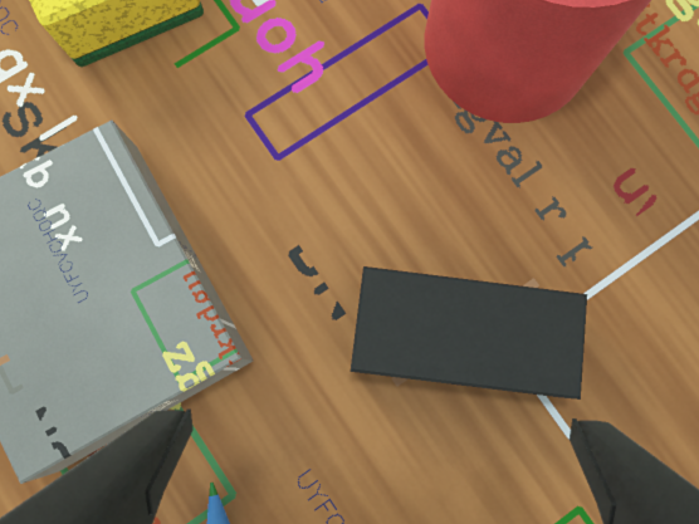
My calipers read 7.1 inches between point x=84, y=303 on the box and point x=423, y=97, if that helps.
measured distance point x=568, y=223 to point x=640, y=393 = 3.3 inches
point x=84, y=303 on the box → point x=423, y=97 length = 7.1 inches
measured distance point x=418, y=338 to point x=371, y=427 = 2.1 inches
